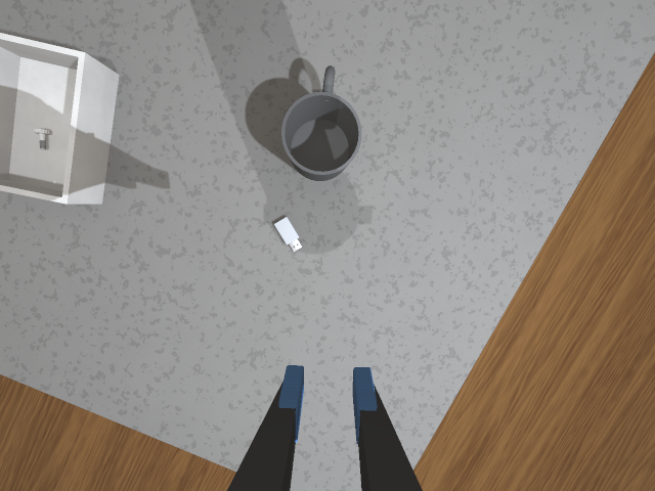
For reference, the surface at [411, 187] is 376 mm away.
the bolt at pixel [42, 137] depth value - 342 mm.
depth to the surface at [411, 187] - 376 mm.
